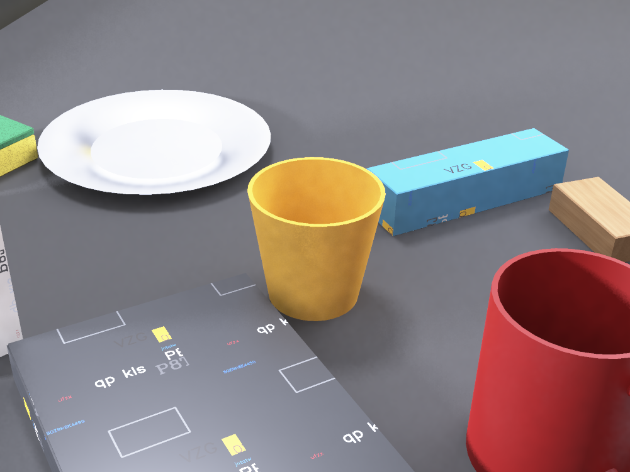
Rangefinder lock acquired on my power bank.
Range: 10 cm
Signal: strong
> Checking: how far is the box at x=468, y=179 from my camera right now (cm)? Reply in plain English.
Approximately 69.5 cm.
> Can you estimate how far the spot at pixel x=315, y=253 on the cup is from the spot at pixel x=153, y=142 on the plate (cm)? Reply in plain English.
Close to 30.2 cm.
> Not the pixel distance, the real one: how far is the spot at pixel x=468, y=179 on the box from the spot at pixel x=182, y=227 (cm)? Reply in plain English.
roughly 22.8 cm
